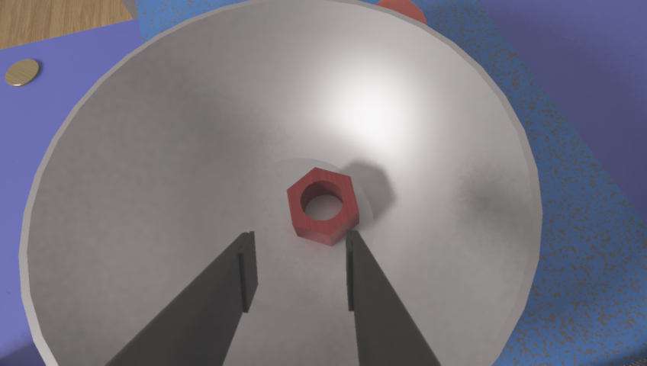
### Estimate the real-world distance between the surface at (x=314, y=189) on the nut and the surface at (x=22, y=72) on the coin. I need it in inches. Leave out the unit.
9

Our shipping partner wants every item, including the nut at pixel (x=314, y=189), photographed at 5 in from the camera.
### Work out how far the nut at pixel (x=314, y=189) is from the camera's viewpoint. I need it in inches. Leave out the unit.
8.1

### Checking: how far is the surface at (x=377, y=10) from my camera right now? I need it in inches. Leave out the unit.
7.3

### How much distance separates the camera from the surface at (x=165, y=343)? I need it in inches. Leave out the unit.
2.5

